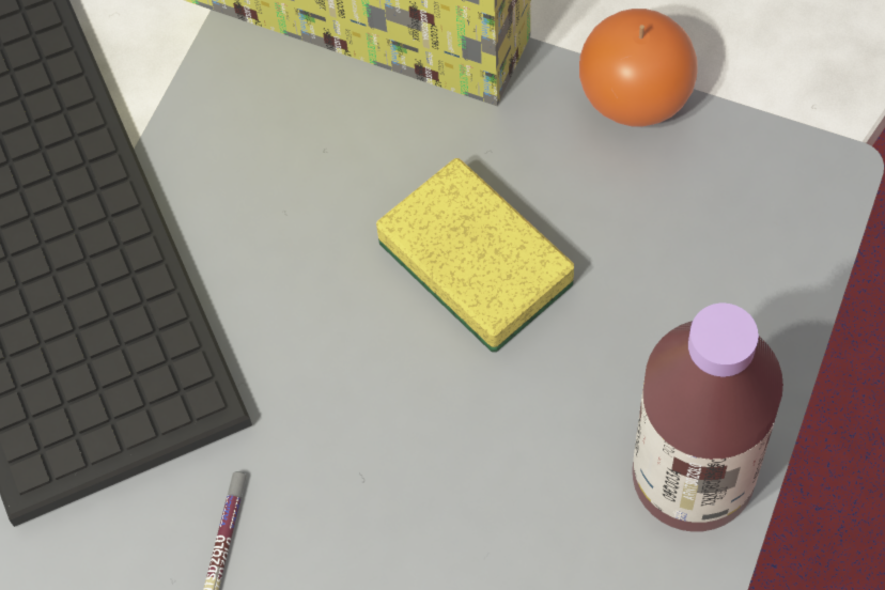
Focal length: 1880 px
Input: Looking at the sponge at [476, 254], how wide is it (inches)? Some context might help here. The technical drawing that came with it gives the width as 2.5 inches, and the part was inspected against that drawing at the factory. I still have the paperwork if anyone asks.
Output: 2.5 inches
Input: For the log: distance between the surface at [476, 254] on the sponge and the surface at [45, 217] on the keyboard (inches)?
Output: 9.2 inches
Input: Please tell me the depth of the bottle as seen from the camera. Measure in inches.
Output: 32.9 inches
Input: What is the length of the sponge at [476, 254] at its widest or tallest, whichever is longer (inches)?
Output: 3.8 inches
